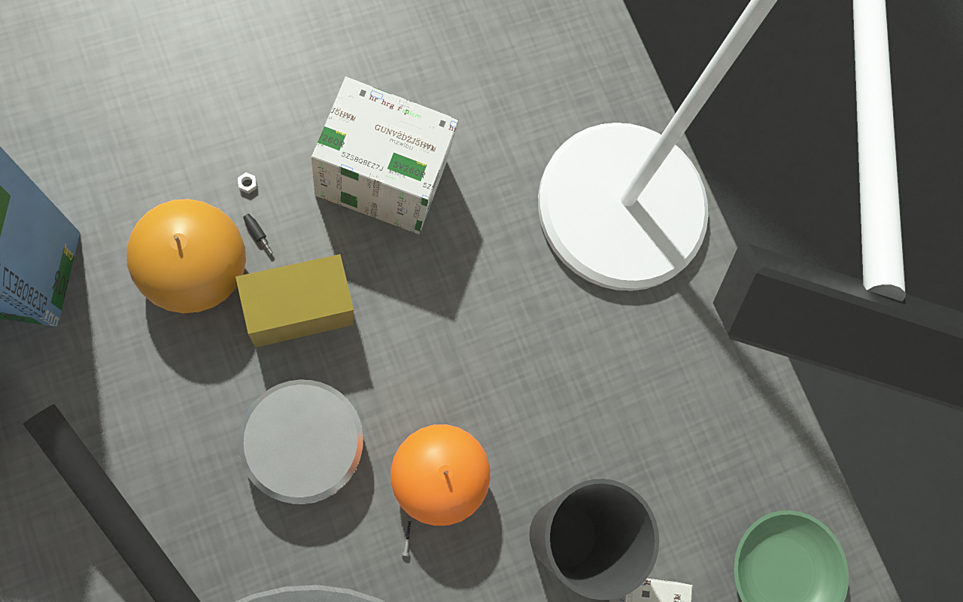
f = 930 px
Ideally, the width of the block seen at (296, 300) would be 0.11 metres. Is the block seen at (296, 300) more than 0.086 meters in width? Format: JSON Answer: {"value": false}
